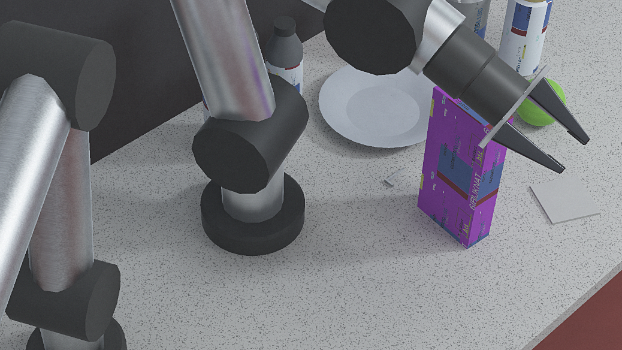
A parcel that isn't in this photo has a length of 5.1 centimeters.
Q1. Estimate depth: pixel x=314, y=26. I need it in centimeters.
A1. It's roughly 226 centimeters from the lens.

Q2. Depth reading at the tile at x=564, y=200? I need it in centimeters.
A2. Roughly 147.3 centimeters.

